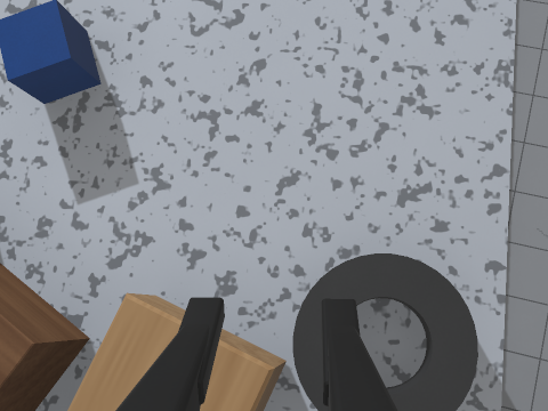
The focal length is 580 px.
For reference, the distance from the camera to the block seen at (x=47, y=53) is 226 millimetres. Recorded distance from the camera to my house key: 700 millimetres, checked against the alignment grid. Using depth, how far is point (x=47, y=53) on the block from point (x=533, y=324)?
roughly 207 millimetres
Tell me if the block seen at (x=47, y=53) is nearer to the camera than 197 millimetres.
no
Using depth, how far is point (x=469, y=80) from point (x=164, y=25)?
roughly 128 millimetres
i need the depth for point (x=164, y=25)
roughly 250 millimetres
